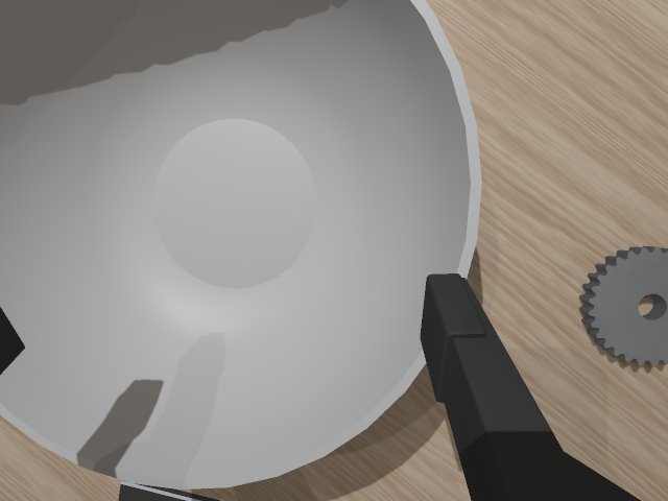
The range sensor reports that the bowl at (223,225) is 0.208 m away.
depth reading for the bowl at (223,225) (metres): 0.208
